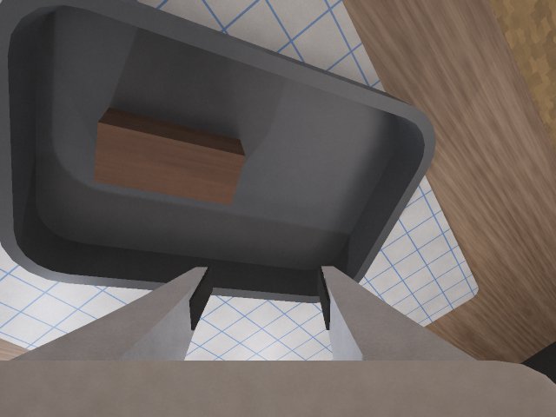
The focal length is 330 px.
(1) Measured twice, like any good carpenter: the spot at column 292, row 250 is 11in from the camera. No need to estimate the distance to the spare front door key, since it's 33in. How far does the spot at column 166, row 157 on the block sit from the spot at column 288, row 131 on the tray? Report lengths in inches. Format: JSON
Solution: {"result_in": 3.2}
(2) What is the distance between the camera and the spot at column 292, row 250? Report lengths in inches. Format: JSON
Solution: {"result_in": 11}
